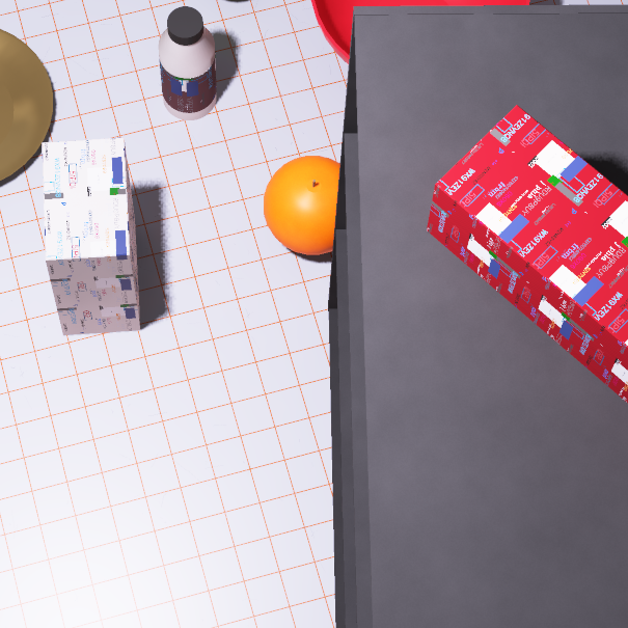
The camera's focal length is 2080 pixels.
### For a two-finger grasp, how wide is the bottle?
4.6 cm.

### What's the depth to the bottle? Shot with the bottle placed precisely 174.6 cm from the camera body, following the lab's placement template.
174.6 cm.

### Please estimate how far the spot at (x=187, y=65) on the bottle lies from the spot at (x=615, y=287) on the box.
66.6 cm.

